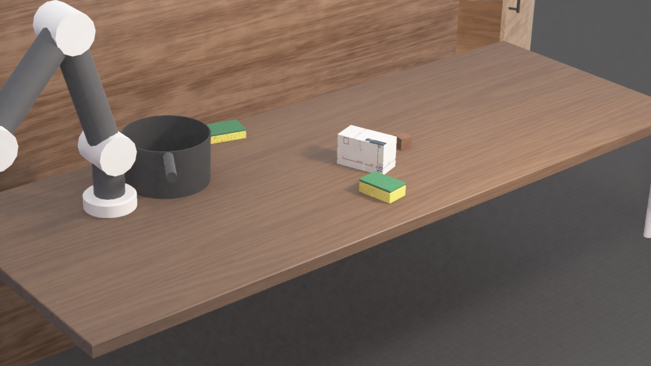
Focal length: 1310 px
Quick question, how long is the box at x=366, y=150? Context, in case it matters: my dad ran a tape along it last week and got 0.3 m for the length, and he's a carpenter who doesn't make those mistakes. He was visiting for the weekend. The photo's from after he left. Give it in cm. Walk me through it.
Actual size = 30.0 cm (your figure)
There's nothing to calculate: the length is 30.0 cm.
